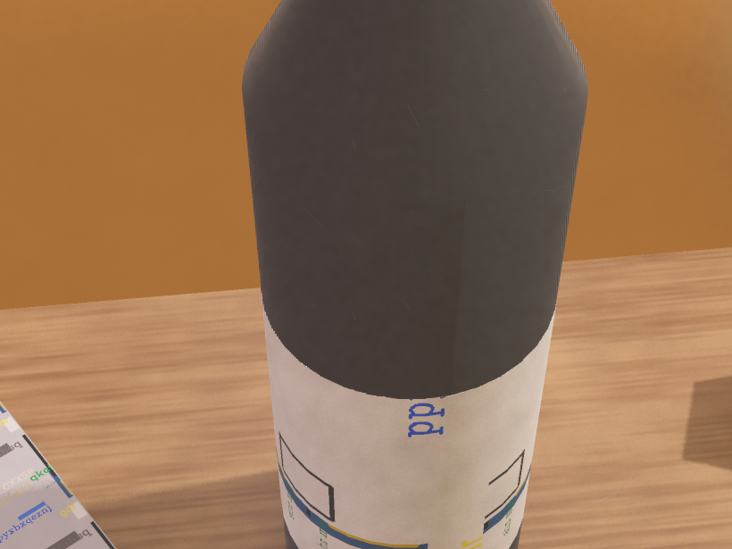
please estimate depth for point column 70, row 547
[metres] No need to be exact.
Around 0.5 m.
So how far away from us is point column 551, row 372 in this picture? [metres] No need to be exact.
0.58 m from the camera.
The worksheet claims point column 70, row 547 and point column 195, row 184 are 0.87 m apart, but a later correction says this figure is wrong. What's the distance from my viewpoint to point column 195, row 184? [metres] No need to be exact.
0.97 m or so.
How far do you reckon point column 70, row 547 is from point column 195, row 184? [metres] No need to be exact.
They're about 0.49 m apart.
